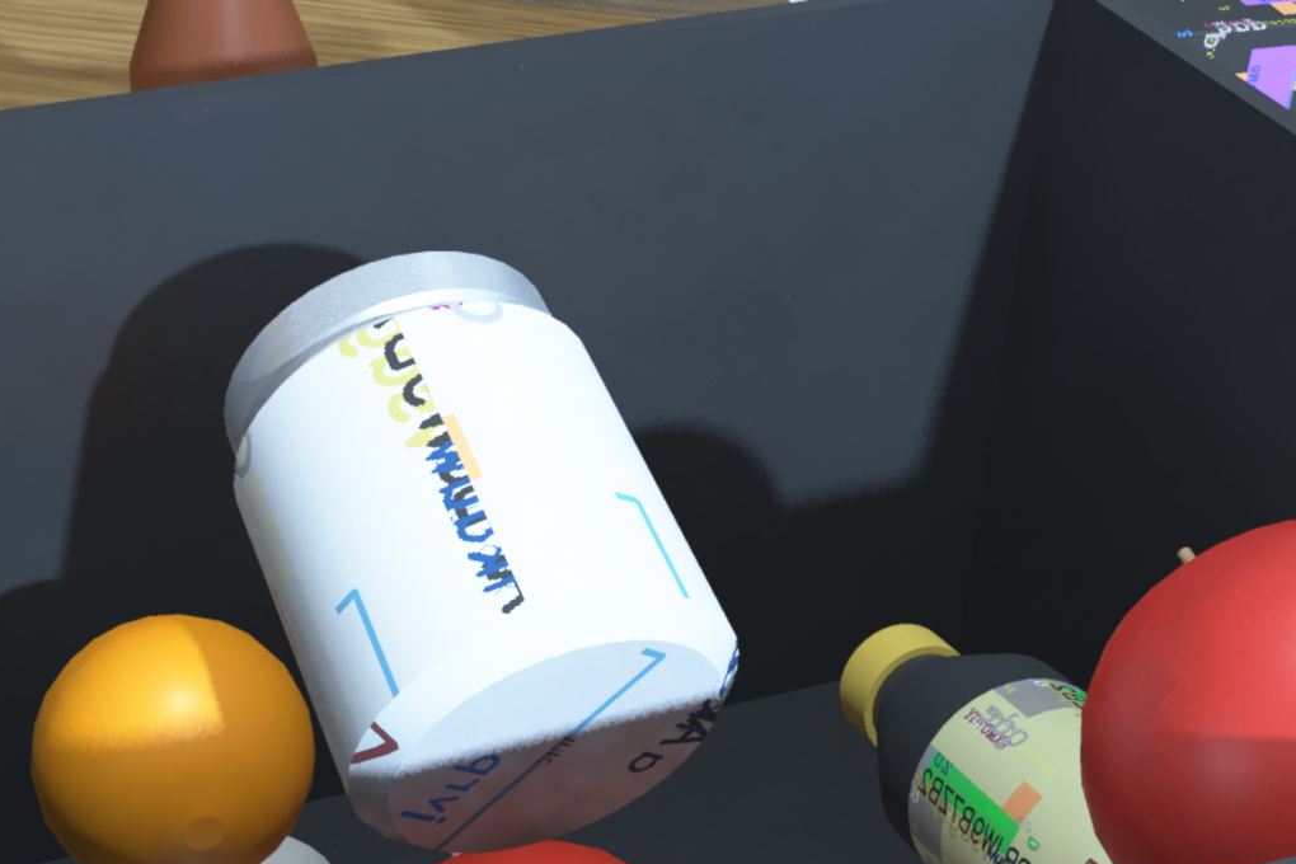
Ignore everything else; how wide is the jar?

Approx. 7.7 centimeters.

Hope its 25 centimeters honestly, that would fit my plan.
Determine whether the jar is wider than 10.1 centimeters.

No.

